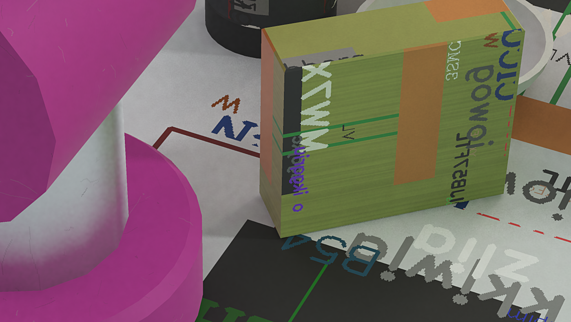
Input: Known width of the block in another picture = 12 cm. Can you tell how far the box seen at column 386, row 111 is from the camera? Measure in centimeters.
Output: 59.8 cm
